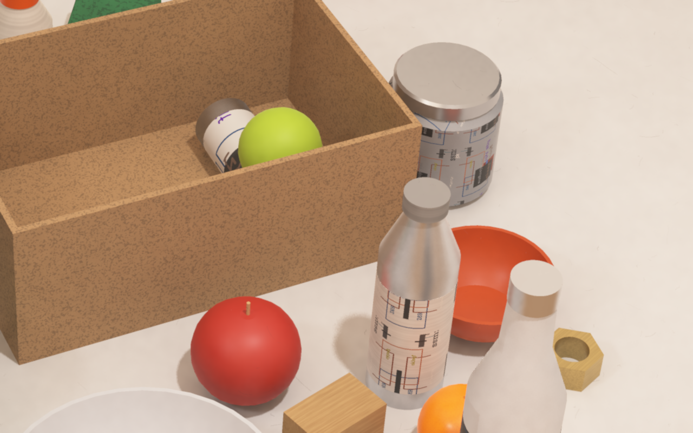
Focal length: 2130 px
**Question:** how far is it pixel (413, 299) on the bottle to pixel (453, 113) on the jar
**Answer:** Somewhere around 21 cm.

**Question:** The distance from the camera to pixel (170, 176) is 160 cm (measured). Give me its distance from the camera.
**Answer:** 160 cm.

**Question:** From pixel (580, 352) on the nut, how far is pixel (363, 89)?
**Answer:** It comes to 25 cm.

